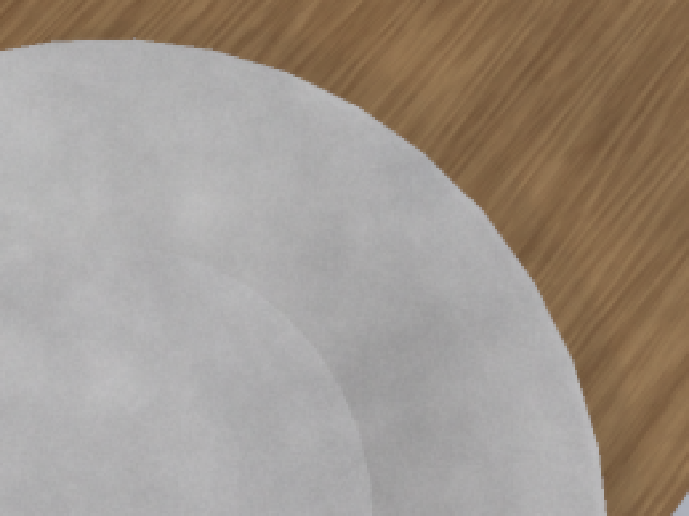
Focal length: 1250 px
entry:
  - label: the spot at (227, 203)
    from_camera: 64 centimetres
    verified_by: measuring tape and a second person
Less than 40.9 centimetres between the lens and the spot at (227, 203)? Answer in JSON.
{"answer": false}
